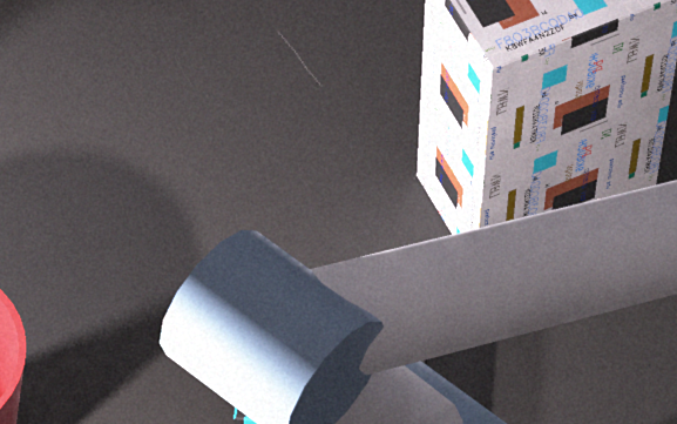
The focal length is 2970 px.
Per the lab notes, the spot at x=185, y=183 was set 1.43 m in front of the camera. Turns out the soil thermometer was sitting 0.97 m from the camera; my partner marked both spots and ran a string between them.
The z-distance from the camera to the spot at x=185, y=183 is 1.43 m.
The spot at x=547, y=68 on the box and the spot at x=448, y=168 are 0.11 m apart.
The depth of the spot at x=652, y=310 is 1.39 m.
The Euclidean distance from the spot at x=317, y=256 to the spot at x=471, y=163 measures 0.1 m.
